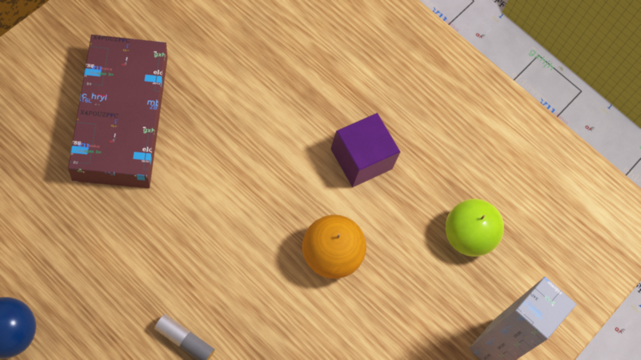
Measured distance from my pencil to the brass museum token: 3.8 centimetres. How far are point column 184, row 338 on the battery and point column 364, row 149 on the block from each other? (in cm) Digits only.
30.5
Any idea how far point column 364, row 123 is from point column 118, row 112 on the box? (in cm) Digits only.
29.4
